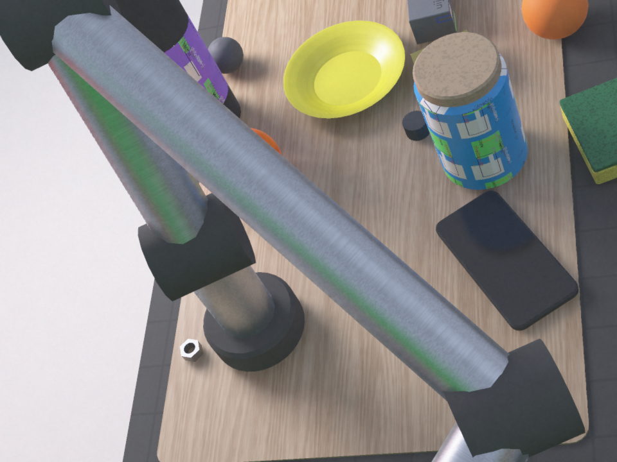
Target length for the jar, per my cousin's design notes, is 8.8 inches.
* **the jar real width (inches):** 3.3
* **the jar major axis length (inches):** 6.3
